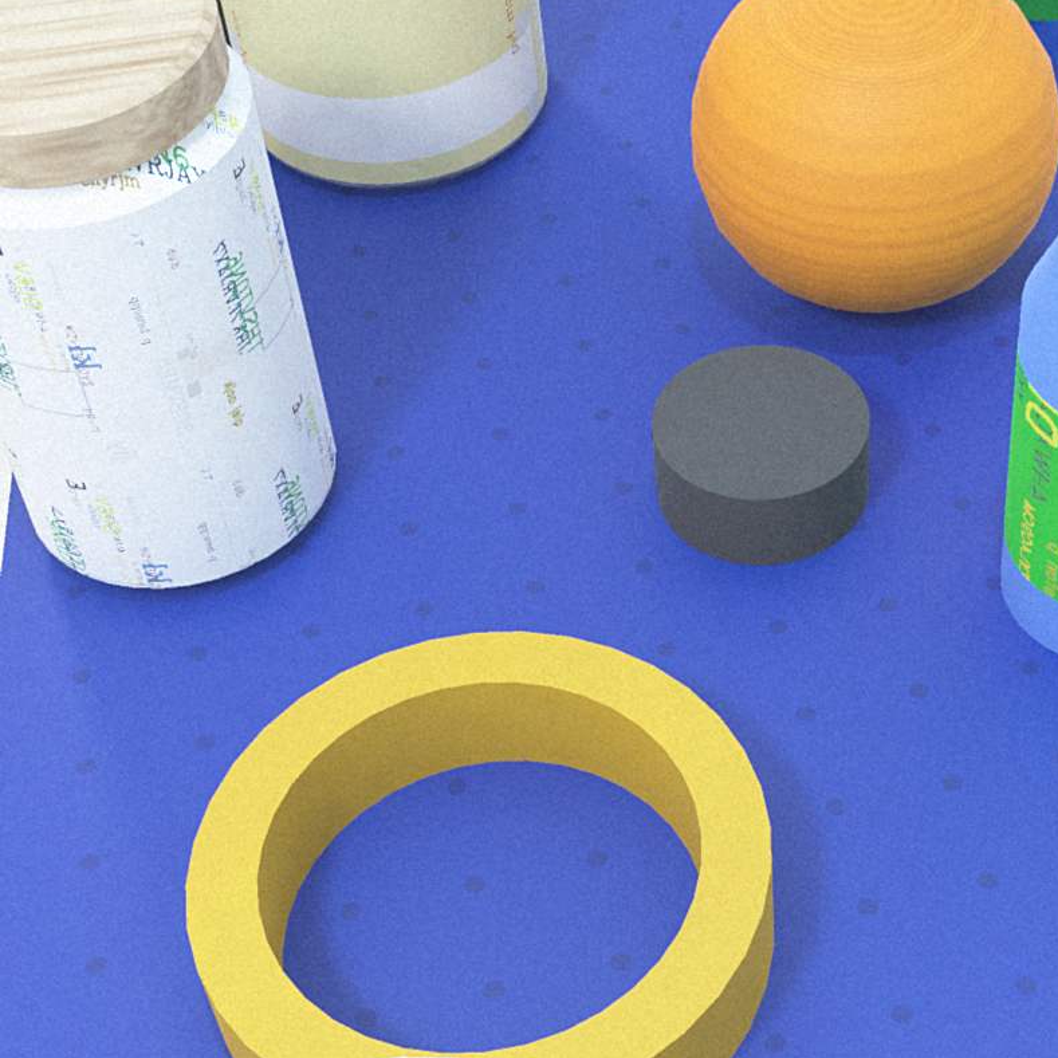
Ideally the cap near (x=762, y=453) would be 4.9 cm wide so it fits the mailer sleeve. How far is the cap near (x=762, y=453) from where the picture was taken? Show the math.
Real span: about 4.3 cm
Opposite edges: (655, 455), (868, 455)
Span in the image = 868 - 655 = 213 px
Focal length: about 2300 px
Depth = focal length * real span / span in the image = 2300 * 4.3 / 213 = 46.4 cm
